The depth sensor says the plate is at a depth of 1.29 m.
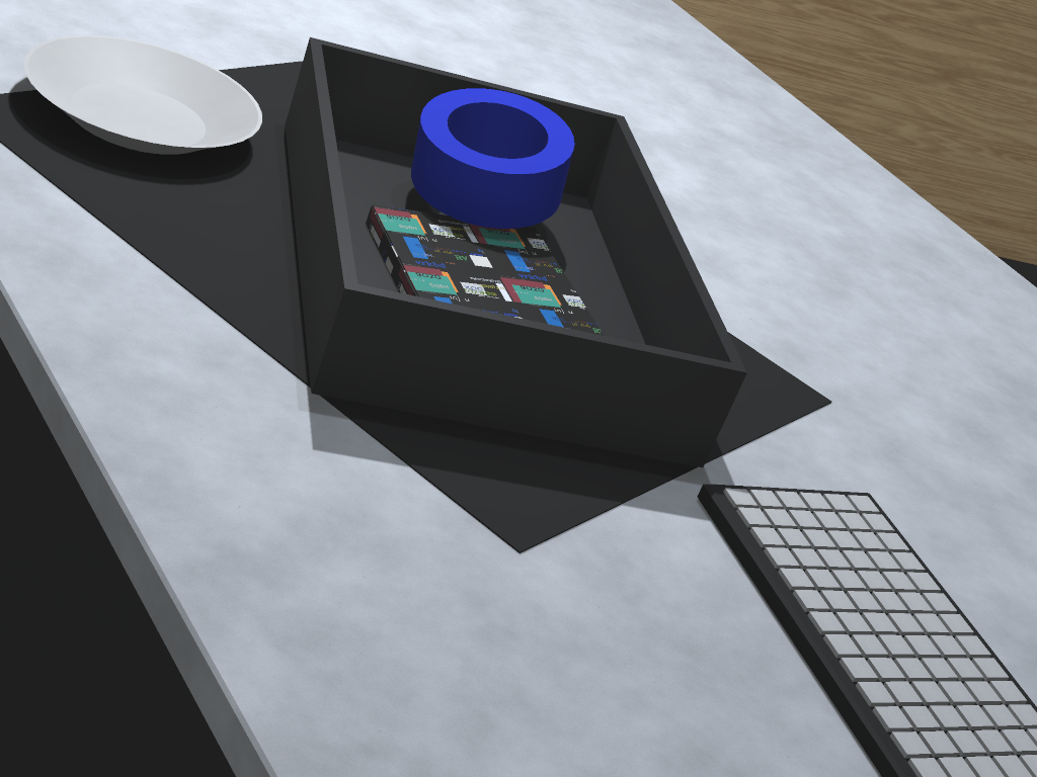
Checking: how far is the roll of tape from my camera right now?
approximately 1.22 m

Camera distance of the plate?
1.29 m

